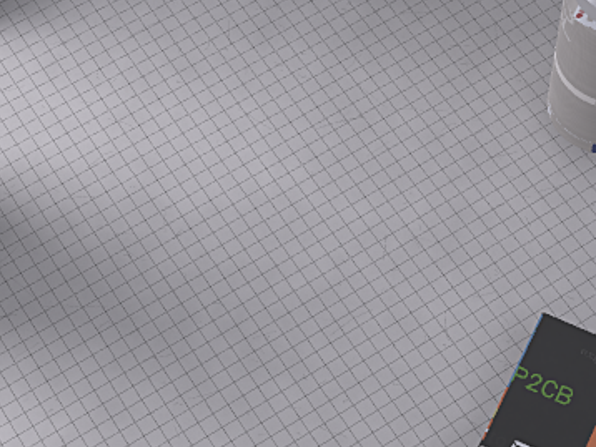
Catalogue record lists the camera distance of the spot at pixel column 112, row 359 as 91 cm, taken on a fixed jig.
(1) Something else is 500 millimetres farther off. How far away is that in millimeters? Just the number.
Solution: 1410
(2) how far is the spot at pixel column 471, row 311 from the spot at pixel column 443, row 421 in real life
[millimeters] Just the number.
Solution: 62
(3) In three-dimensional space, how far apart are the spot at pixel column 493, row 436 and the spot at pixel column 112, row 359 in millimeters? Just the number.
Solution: 200
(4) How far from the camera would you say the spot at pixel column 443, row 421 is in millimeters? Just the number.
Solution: 887
